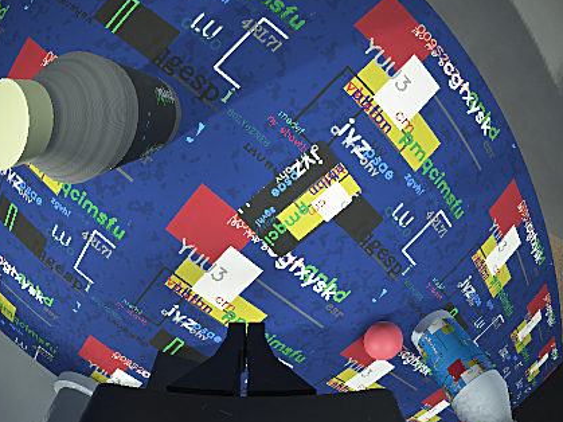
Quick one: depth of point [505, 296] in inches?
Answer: 11.3 inches.
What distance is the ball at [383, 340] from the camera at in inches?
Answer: 9.3 inches.
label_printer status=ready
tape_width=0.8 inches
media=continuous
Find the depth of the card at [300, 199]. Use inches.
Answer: 8.7 inches.
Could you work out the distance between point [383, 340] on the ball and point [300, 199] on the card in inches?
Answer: 6 inches.
